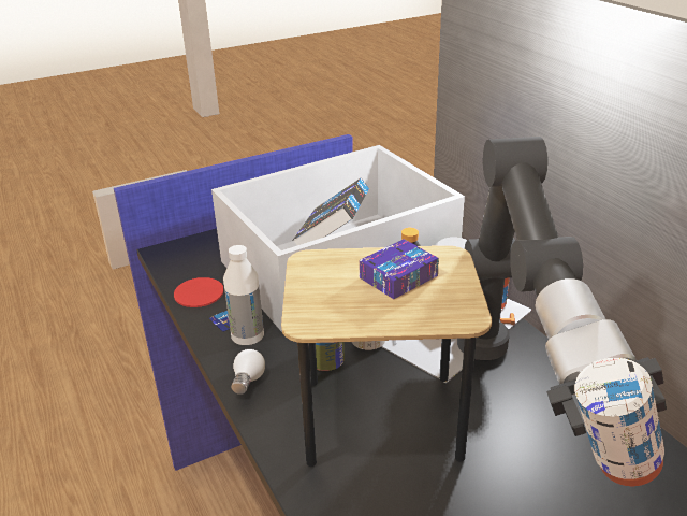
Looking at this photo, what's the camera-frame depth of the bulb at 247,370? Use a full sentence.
Relative to the camera, the bulb at 247,370 sits at a depth of 116.1 cm.

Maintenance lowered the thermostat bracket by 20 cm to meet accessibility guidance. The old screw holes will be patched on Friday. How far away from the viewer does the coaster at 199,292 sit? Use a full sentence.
The camera sees the coaster at 199,292 at a depth of 141.5 cm.

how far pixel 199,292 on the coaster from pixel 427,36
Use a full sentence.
Measured point to point, pixel 199,292 on the coaster and pixel 427,36 are 486.3 cm apart.

